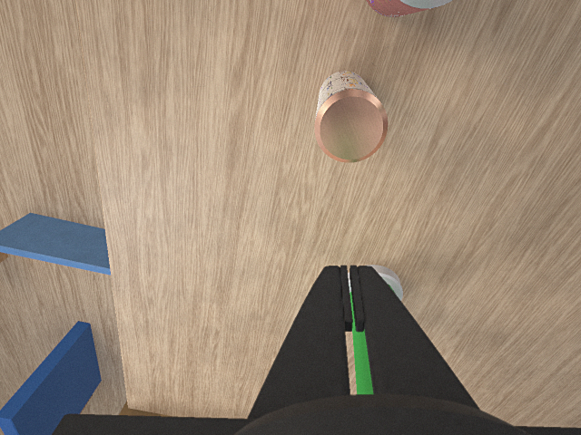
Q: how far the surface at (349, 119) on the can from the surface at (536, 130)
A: 26cm
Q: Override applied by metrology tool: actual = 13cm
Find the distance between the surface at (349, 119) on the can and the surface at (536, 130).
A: 13cm
